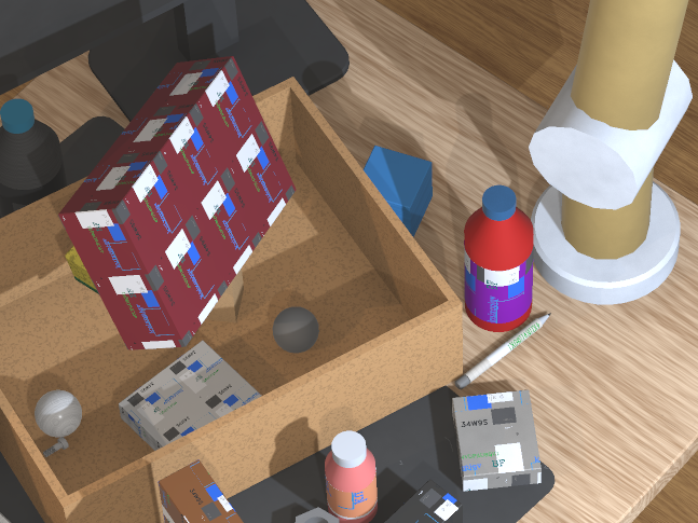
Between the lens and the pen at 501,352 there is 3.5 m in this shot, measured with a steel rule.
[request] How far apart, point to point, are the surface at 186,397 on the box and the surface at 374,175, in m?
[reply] approximately 0.34 m
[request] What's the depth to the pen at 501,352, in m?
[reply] 3.5 m
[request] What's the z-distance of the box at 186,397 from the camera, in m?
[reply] approximately 3.45 m
